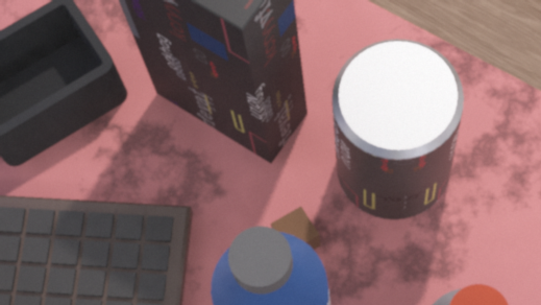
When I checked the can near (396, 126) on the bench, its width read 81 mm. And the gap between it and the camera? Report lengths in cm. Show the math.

True size ≈ 8.1 cm (from the question)
Edges: (335, 133), (458, 125)
Apparent size = √((458 - 335)² + (133 - 125)²) = 123 px
Focal length ≈ 1120 px
Distance = focal length · true size / apparent size = 1120 · 8.1 / 123 = 73.8 cm
